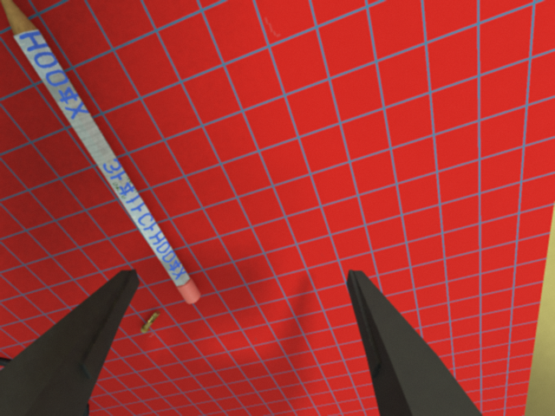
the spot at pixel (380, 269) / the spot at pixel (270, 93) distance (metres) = 0.108
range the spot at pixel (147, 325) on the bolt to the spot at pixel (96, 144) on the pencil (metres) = 0.115
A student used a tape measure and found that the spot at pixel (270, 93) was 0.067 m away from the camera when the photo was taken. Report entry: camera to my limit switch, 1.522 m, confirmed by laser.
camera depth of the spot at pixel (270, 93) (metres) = 0.067
